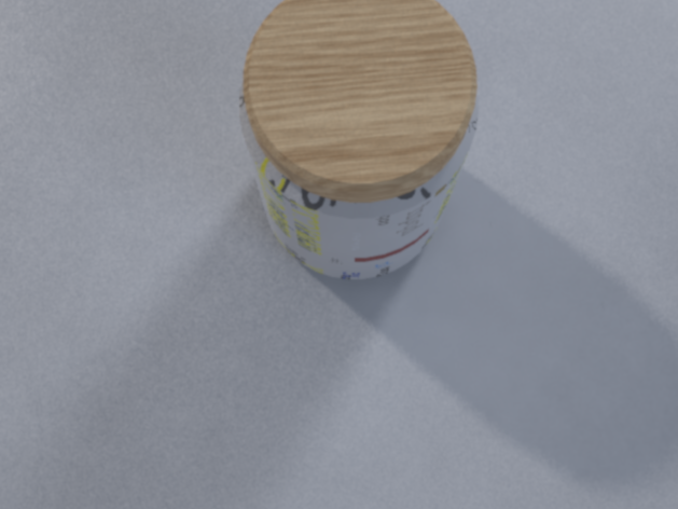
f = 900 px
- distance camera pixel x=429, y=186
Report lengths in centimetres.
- approximately 27.7 cm
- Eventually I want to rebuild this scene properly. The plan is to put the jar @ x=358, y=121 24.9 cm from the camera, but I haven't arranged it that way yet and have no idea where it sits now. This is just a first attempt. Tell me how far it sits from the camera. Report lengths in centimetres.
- approximately 26.3 cm
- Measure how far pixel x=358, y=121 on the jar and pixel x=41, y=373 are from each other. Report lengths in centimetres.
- approximately 18.5 cm
